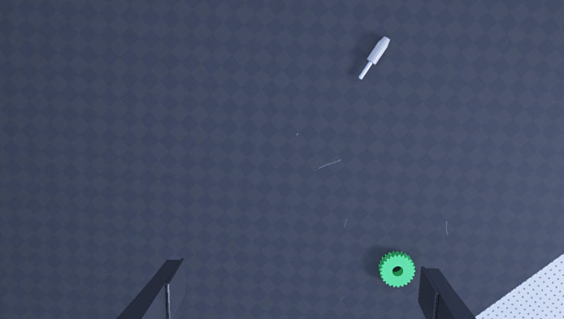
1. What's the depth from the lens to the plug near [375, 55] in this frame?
Its depth is about 39.1 centimeters.
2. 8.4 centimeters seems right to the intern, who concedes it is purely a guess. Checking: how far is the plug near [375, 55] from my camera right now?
39.1 centimeters, roughly.
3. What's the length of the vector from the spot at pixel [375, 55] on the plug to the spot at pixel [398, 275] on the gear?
Just about 21.2 centimeters.
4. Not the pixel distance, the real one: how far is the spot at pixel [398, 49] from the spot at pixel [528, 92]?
Approximately 12.6 centimeters.
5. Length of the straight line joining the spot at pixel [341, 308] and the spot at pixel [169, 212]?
The distance is about 19.8 centimeters.
